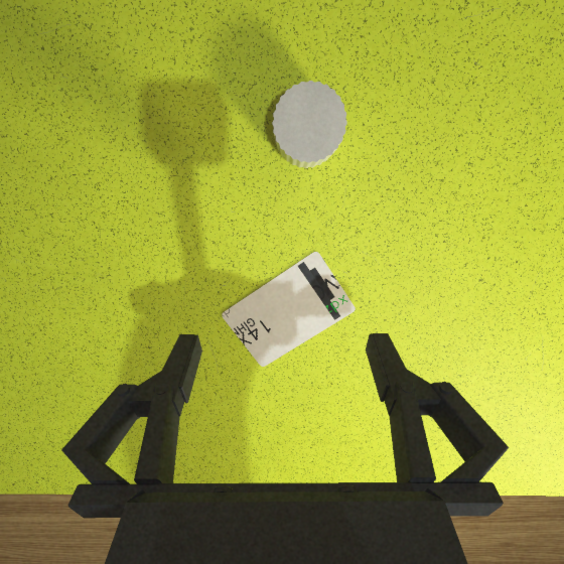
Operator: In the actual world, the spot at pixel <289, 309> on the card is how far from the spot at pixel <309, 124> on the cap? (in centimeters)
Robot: 12.1 cm
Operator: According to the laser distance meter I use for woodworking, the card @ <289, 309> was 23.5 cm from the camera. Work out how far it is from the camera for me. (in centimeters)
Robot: 23.5 cm
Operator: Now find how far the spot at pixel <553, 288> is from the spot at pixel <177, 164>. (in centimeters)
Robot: 30.2 cm
